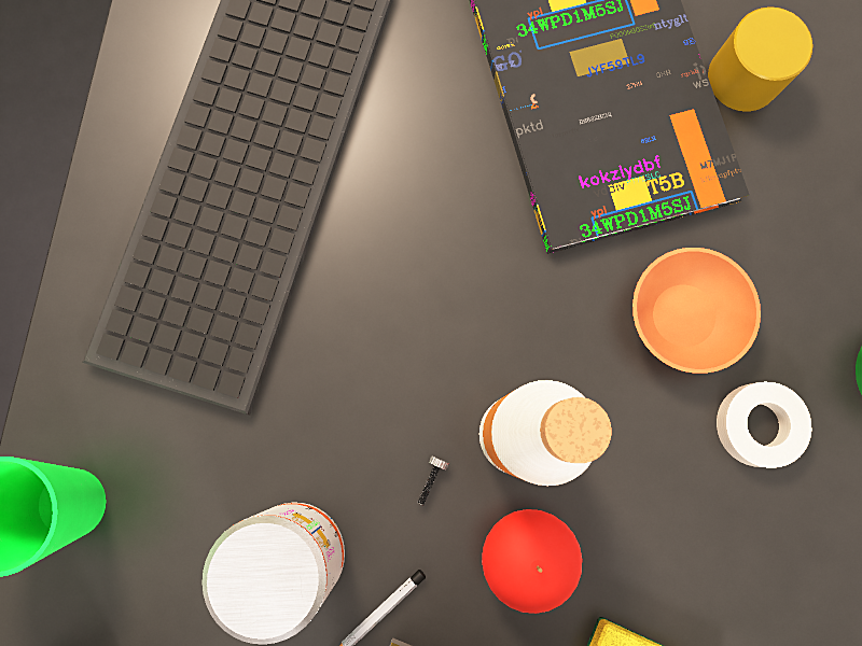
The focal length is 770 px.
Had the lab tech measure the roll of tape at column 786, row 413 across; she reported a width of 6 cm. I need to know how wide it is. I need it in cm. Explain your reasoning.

Real size = 6.0 cm (given)
There's nothing to calculate: the width is 6.0 cm.
